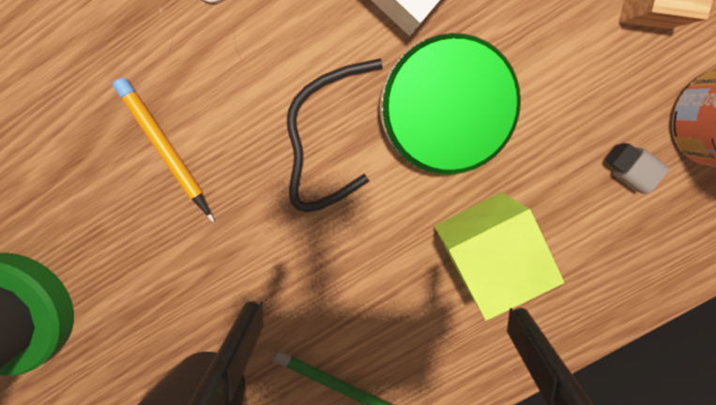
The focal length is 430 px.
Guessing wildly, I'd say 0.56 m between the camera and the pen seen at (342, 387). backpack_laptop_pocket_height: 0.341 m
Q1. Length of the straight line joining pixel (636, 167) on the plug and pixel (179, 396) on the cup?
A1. 0.33 m.

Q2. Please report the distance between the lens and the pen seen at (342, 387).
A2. 0.333 m.

